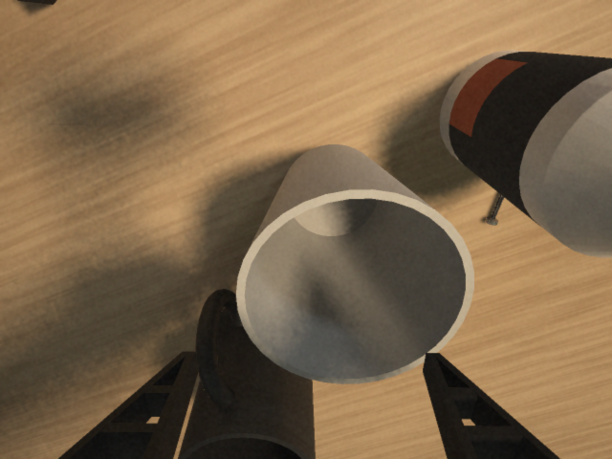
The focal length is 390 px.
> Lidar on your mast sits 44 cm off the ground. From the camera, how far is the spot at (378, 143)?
21.8 cm from the camera.
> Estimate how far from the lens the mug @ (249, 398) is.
It's roughly 18.9 cm from the lens.
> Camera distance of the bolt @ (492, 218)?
That's 23.6 cm.
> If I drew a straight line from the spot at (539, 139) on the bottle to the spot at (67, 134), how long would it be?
That's roughly 22.5 cm.
